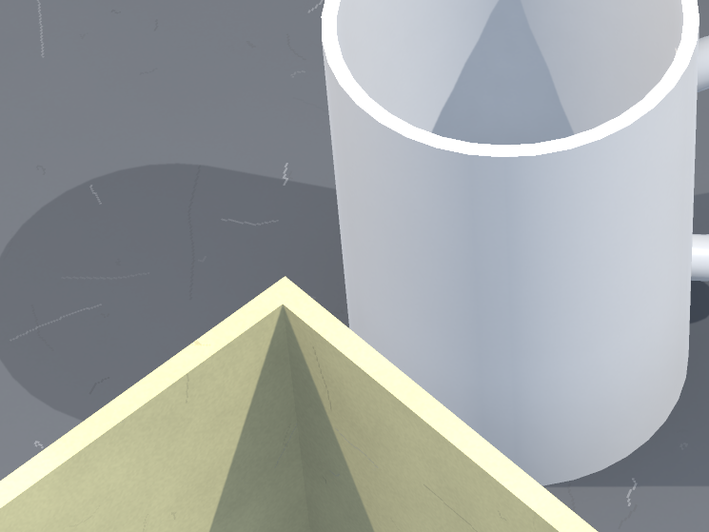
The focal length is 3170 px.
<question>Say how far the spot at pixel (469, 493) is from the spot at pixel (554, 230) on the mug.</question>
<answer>About 9 cm.</answer>
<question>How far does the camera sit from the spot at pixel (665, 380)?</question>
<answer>About 66.7 cm.</answer>
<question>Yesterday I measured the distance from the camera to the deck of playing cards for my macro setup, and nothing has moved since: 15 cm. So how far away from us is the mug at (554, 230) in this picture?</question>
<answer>About 60.8 cm.</answer>
